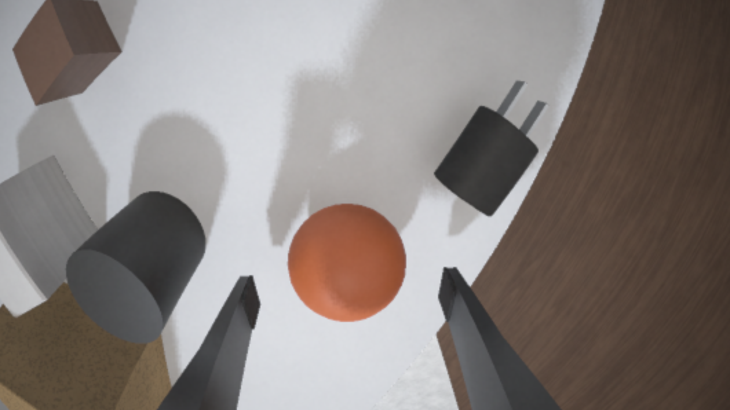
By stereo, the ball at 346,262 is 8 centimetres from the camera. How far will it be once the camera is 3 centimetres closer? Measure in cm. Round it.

5 centimetres.

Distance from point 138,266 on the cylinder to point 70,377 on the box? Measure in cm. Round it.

Approx. 8 centimetres.

